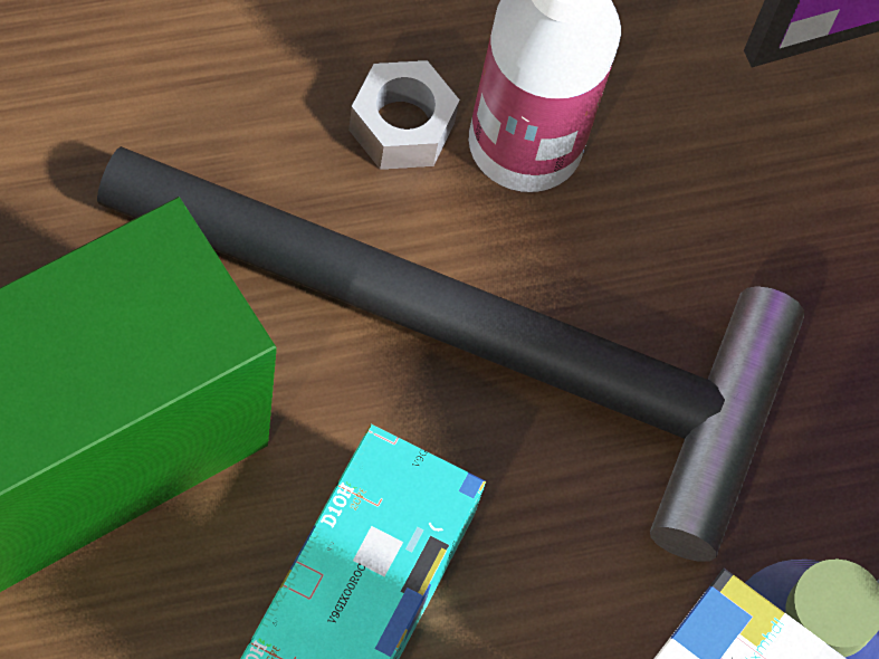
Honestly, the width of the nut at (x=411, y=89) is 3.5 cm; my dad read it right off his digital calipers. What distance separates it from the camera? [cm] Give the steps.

Actual span = 3.5 cm (your figure)
Endpoints: (359, 93), (447, 137)
Span in pixels = sqrt((447 - 359)^2 + (137 - 93)^2) = 98 px
Focal length: about 2410 px
Depth = focal length * actual span / span in pixels = 2410 * 3.5 / 98 = 86.1 cm
